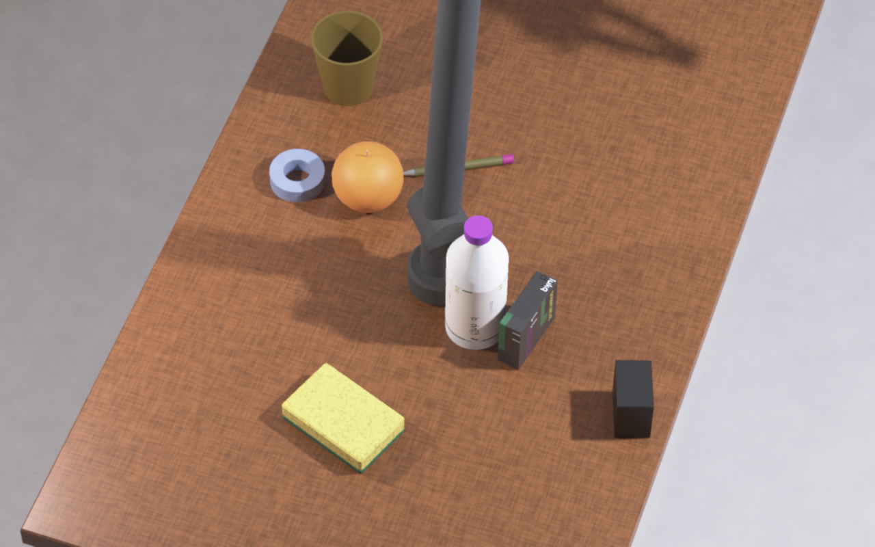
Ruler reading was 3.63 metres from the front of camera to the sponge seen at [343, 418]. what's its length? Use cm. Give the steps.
Distance = 363.0 cm (given)
Endpoints: (300, 387), (386, 449)
Span in pixels = sqrt((386 - 300)^2 + (449 - 387)^2) = 106 px
Focal length ≈ 2860 px
Physical span = distance * span in pixels / focal length = 363.0 * 106 / 2860 = 13.5 cm
